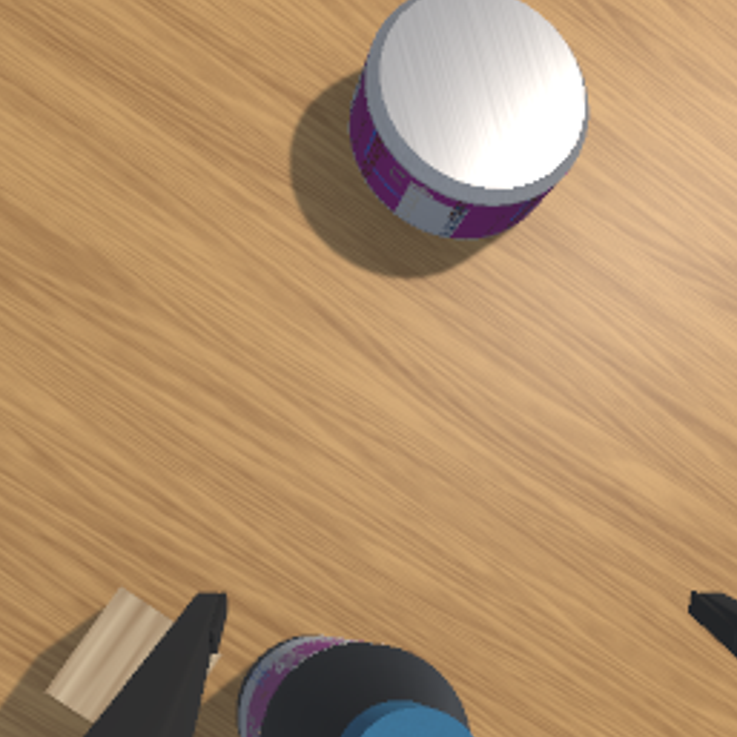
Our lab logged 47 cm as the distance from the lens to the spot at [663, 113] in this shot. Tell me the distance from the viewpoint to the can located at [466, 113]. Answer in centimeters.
That's 38.5 cm.
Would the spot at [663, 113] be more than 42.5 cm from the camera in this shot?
Yes
